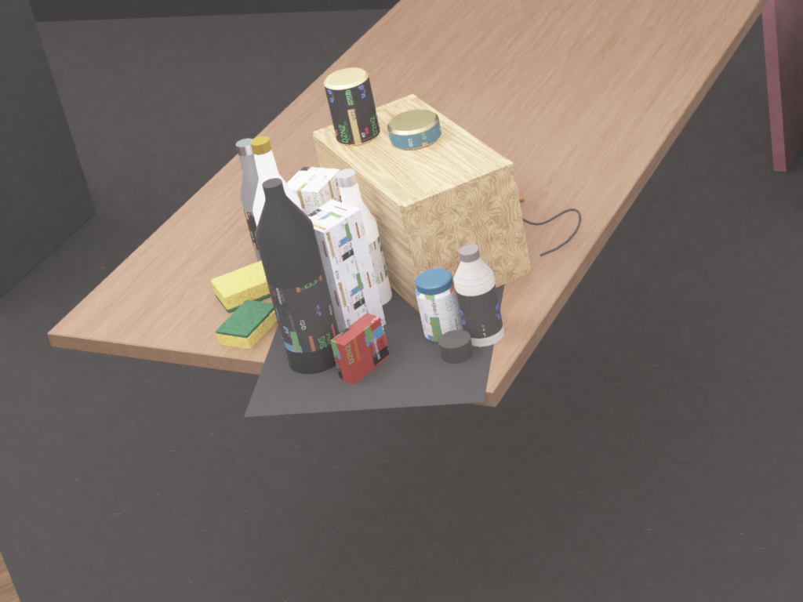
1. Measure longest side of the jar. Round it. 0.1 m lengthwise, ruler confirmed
0.1 m
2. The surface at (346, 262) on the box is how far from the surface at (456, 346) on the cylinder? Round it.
0.2 m
